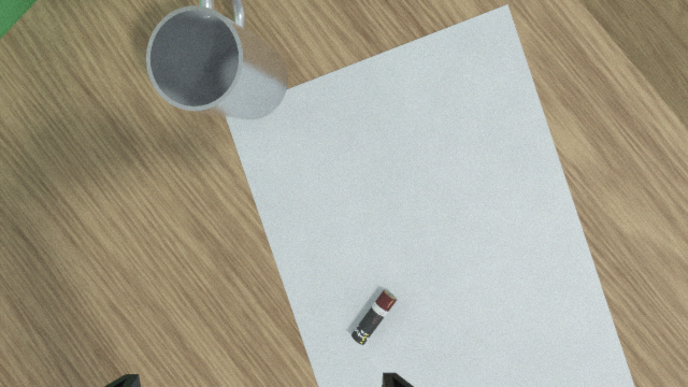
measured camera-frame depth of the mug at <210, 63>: 45.5 cm
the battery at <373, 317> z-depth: 44.9 cm
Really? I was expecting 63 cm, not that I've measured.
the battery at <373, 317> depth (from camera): 44.9 cm
